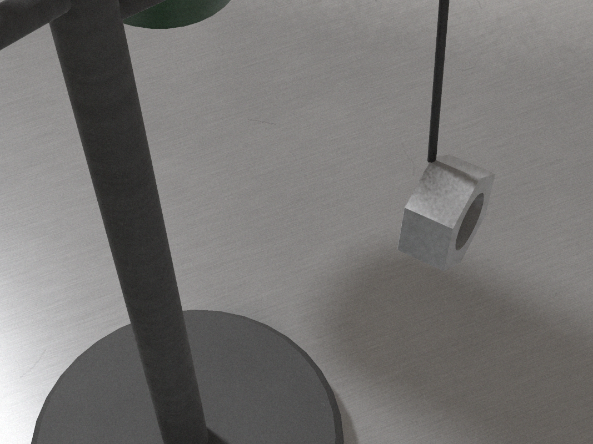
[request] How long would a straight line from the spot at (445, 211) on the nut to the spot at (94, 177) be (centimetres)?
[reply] 11.5 cm.
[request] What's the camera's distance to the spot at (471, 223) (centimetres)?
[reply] 41.1 cm.
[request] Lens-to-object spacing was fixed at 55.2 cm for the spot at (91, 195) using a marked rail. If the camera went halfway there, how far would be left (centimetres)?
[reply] 27.6 cm.
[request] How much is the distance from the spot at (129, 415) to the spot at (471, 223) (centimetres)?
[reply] 15.3 cm.
